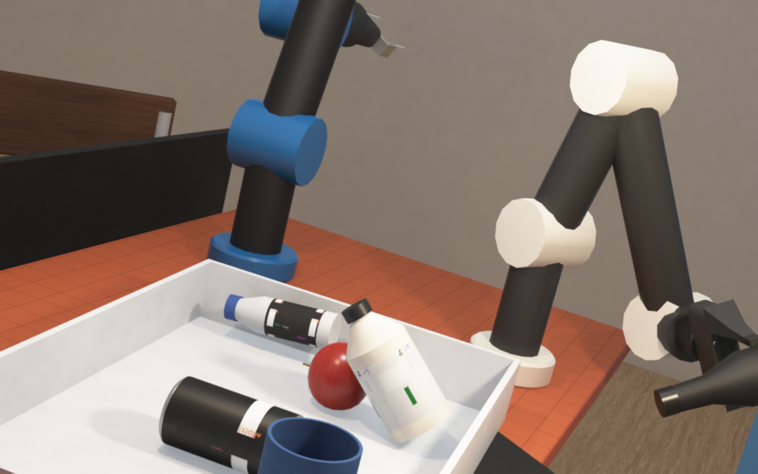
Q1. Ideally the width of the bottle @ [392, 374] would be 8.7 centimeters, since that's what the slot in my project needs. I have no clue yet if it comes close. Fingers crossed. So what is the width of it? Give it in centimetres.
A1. 6.7

